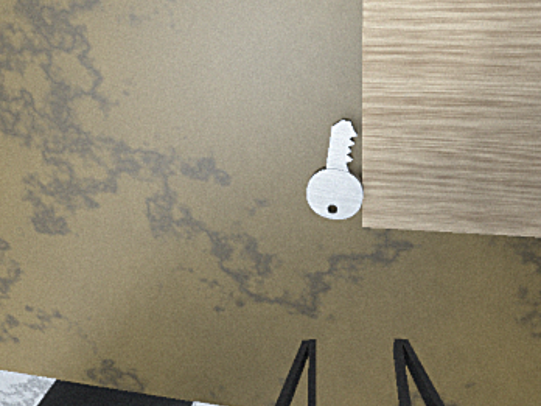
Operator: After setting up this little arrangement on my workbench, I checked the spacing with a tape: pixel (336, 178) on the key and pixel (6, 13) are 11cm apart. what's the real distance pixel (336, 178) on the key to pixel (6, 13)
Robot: 11cm
